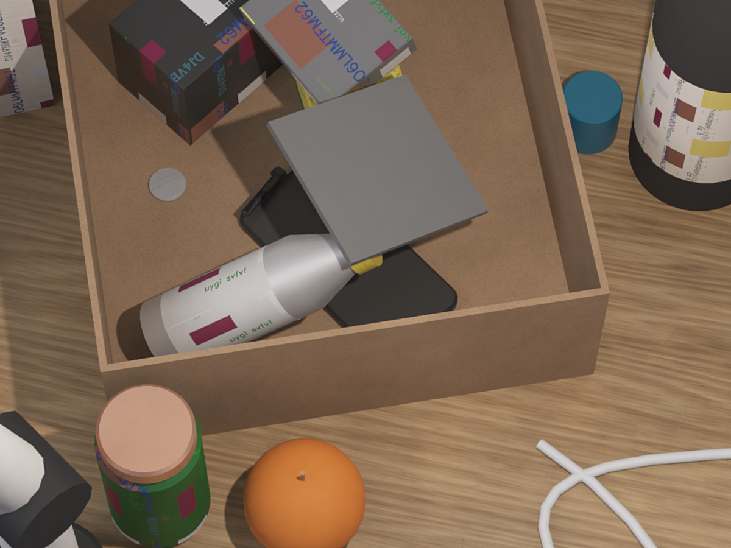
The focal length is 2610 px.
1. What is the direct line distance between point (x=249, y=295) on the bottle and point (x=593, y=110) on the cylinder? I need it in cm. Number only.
26
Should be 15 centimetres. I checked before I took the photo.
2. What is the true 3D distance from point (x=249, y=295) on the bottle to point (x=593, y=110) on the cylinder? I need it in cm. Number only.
15
